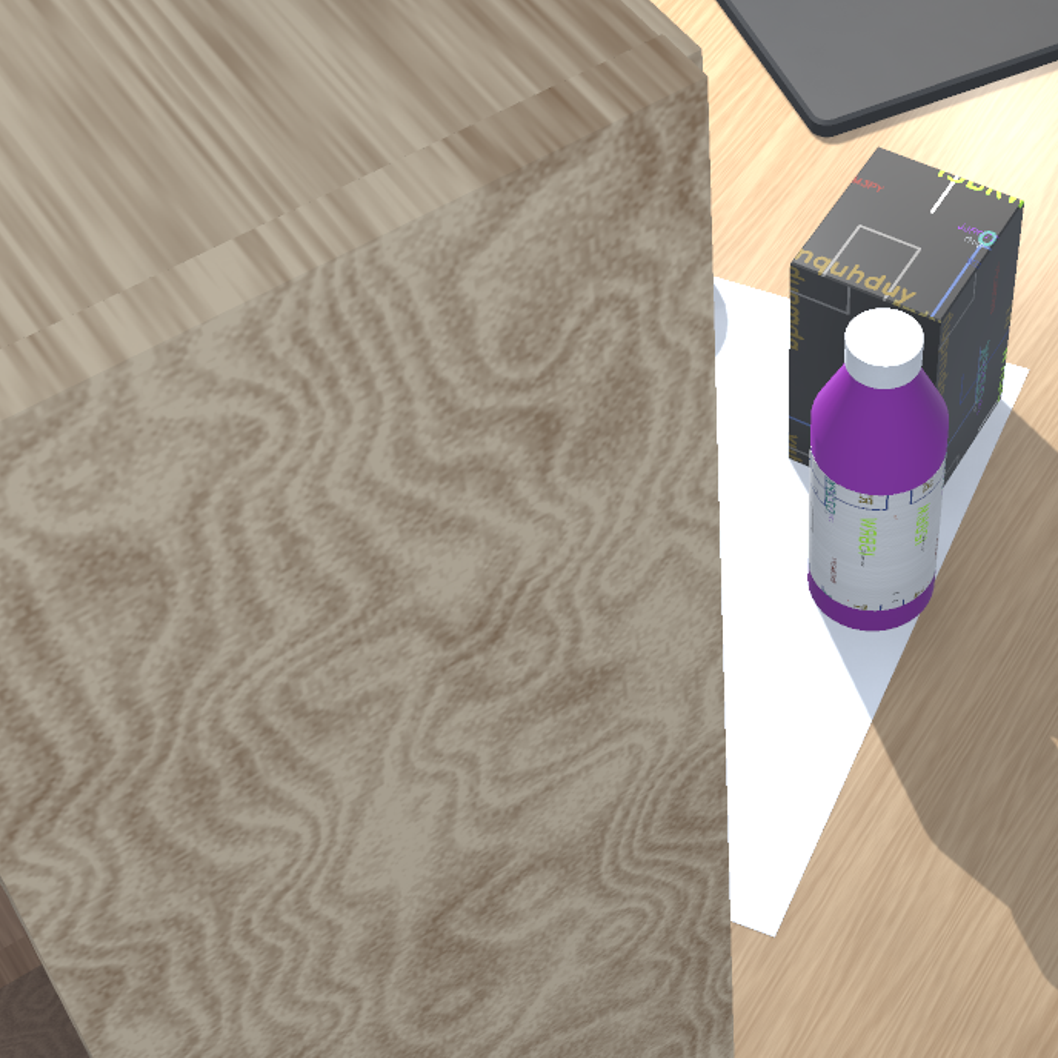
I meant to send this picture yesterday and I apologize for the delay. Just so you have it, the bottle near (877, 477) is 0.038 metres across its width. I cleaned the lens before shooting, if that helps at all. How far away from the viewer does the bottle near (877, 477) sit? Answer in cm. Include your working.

Actual span ≈ 3.8 cm (from the question)
Opposite edges: (811, 467), (943, 471)
Span in pixels = √((943 − 811)² + (471 − 467)²) = 132 px
Focal length ≈ 2370 px
Depth = focal length × actual span / span in pixels = 2370 × 3.8 / 132 = 68.2 cm
